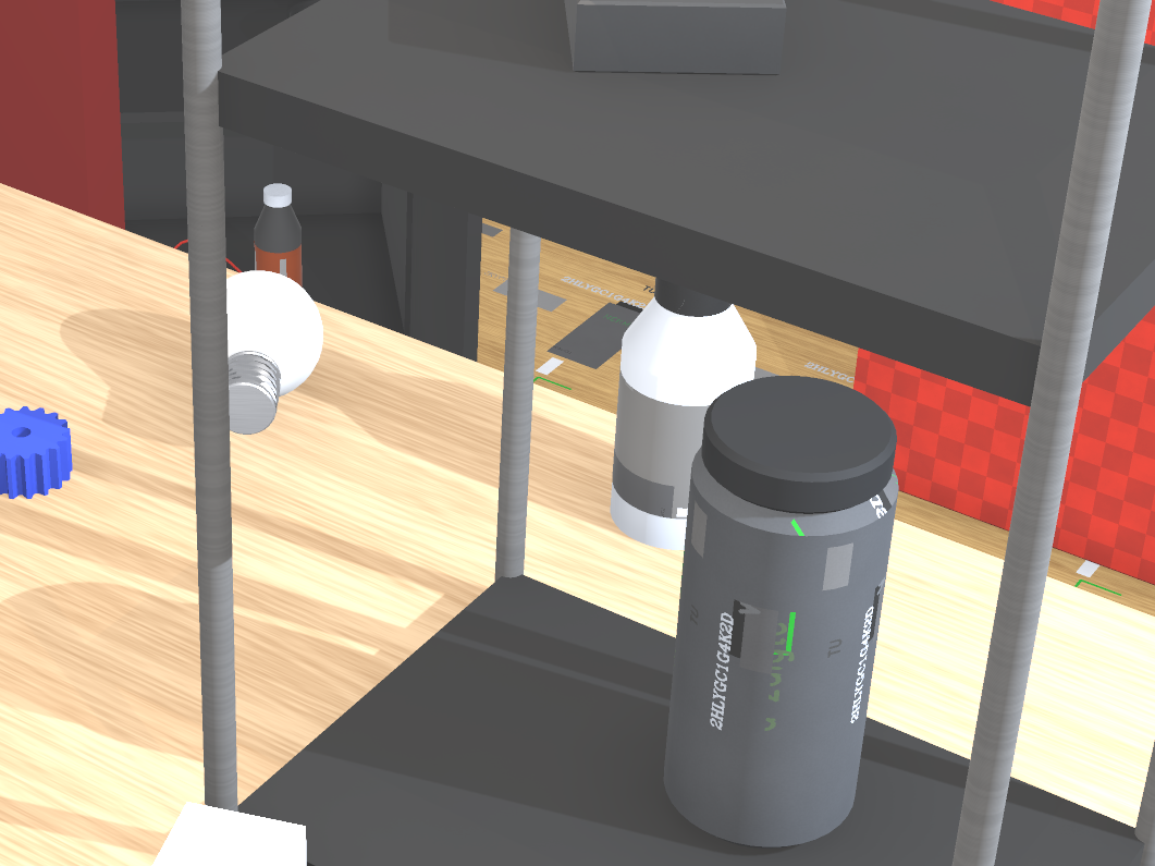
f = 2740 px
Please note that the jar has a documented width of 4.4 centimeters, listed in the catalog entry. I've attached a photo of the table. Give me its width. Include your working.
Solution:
Physical size ≈ 4.4 cm (given)
No estimate is needed, so the answer is 4.4 cm.
